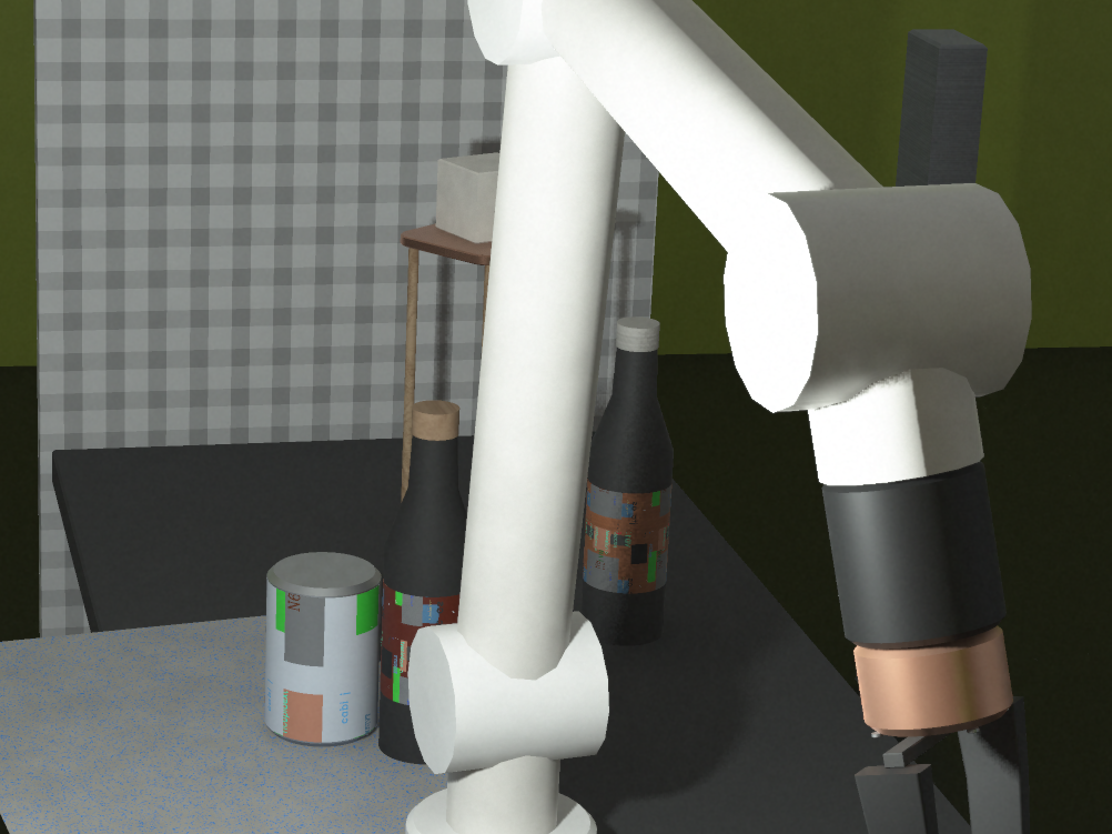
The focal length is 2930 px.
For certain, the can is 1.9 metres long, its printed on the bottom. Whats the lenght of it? I think there's been a mix-up: it looks like 0.13 metres, not 1.9 metres.
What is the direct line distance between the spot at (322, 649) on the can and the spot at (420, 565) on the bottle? ~0.09 metres
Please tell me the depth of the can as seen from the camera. Estimated at 1.88 metres.
